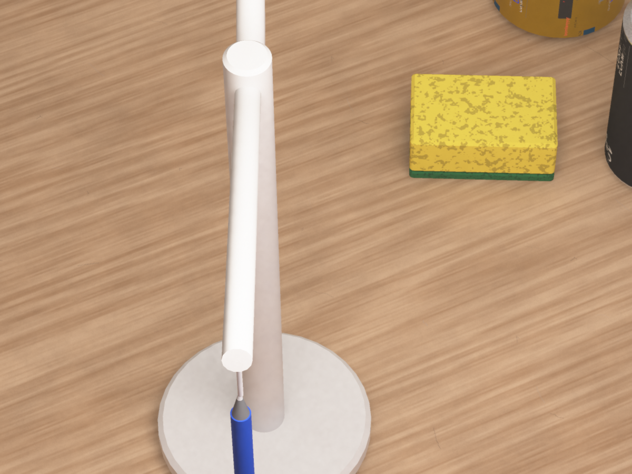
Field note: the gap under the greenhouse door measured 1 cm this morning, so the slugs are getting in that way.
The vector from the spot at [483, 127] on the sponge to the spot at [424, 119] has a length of 3.6 cm.
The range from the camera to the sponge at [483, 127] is 135.7 cm.
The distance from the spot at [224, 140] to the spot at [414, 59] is 13.6 cm.
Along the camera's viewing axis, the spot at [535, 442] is 126 cm out.
